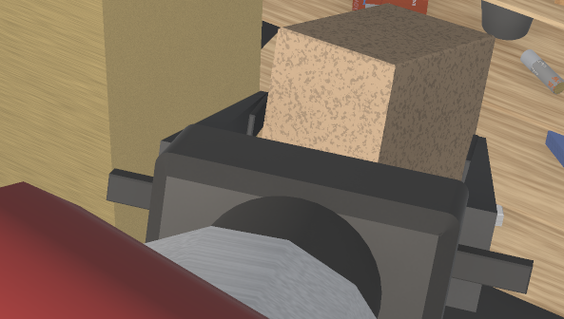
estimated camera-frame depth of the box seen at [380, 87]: 47.5 centimeters
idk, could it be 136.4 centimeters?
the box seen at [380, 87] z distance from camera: 47.5 centimeters
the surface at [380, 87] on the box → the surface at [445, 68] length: 3.7 centimeters
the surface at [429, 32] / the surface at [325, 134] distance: 6 centimeters
